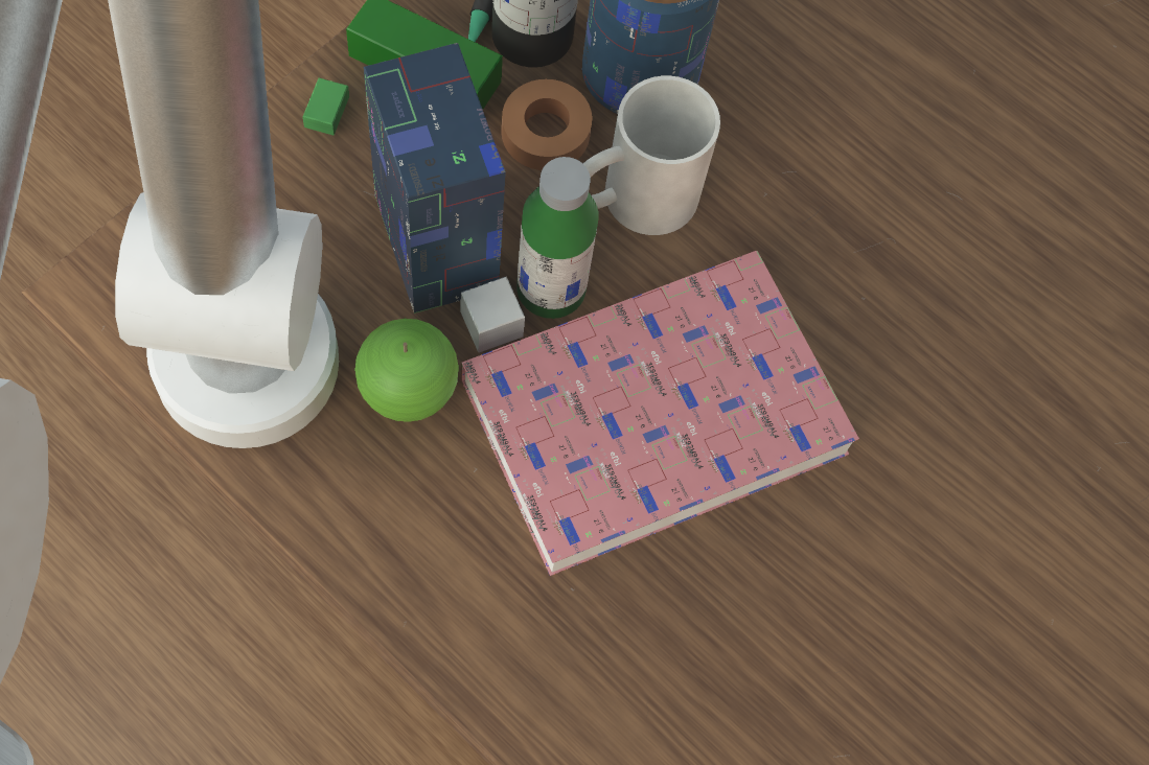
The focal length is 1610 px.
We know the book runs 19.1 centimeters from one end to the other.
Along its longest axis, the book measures 19.1 centimeters.
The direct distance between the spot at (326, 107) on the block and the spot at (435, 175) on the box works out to 18.7 centimeters.
